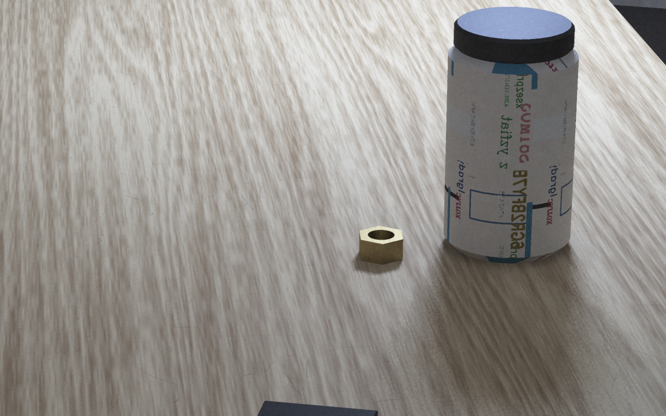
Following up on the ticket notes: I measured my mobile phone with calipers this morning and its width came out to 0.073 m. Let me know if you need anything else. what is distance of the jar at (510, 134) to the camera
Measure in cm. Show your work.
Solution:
Actual size ≈ 7.7 cm
Edge pixels: (446, 132), (574, 137)
Apparent size = √((574 - 446)² + (137 - 132)²) = 128 px
Focal length ≈ 2200 px
Depth = focal length × actual size / apparent size = 2200 × 7.7 / 128 = 132.3 cm
